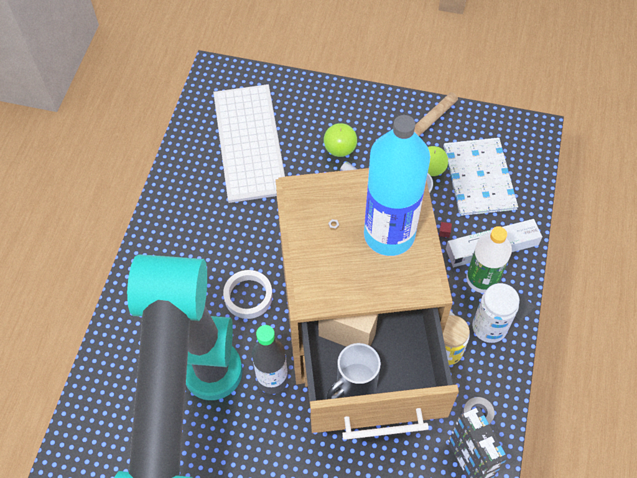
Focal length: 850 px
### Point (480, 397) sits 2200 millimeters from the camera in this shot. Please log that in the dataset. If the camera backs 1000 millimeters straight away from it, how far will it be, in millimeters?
3200 millimeters.

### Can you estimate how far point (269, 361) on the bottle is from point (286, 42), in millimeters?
Around 2657 millimeters.

